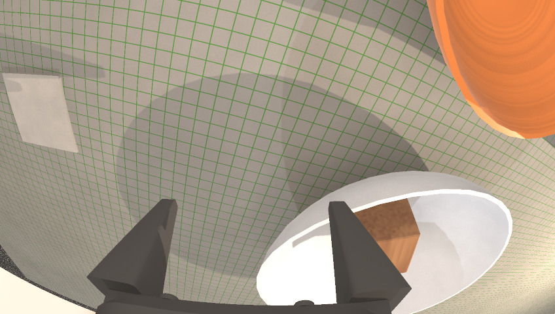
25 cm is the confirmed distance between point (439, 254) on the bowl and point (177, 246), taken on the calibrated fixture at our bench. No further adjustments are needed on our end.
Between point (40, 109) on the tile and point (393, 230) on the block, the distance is 26.2 cm.
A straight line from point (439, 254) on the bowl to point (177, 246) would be 25 cm long.
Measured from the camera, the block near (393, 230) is 16.9 cm away.
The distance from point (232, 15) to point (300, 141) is 8.5 cm.
